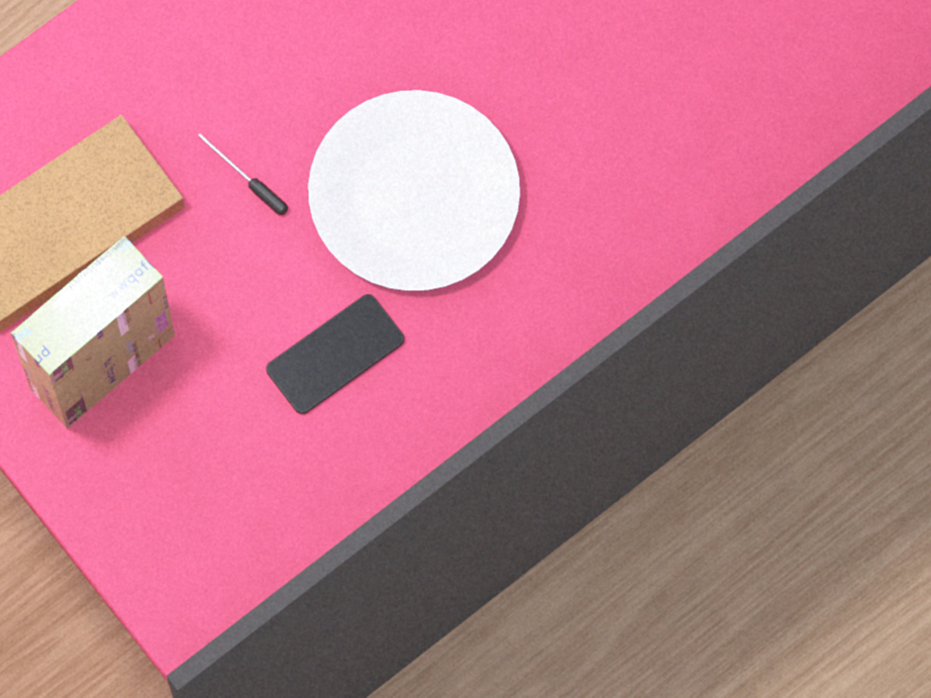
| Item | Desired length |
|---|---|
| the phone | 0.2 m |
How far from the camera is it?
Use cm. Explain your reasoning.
True size ≈ 15.0 cm
Edges: (281, 392), (388, 315)
Apparent size = √((388 − 281)² + (392 − 315)²) = 132 px
Focal length ≈ 3790 px
Distance from the camera = focal length × true size / apparent size = 3790 × 15.0 / 132 = 430.7 cm
